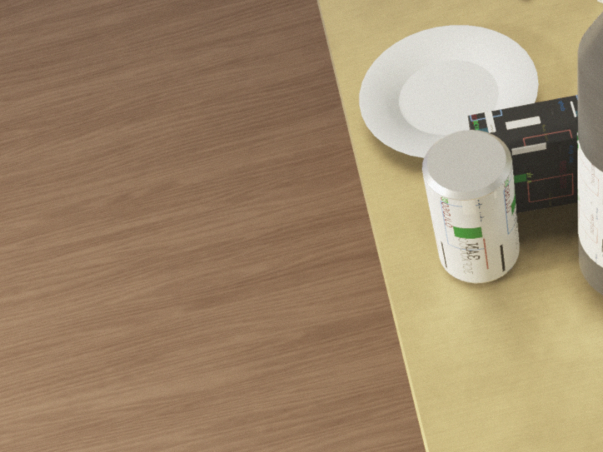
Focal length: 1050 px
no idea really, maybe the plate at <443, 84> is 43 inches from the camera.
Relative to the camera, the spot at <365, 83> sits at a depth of 38.9 inches.
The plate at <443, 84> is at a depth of 38.6 inches.
